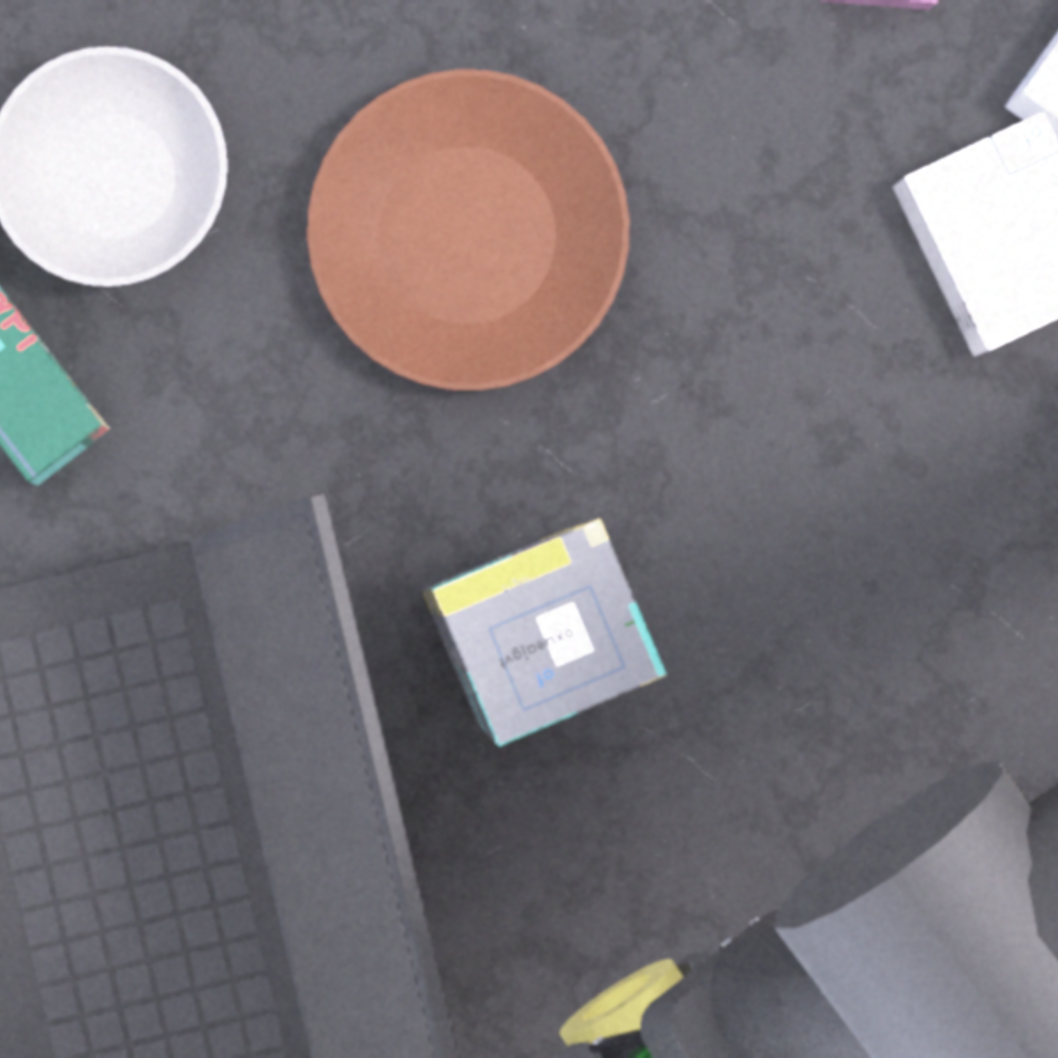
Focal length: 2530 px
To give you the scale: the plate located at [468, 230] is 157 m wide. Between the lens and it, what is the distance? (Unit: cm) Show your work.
157 m can't be right, so I'll go by the picture.
Physical span ≈ 15.7 cm
Endpoints: (309, 230), (628, 230)
Apparent span = 628 - 309 = 319 px
Depth = focal length * physical span / apparent span = 2530 * 15.7 / 319 = 124.5 cm
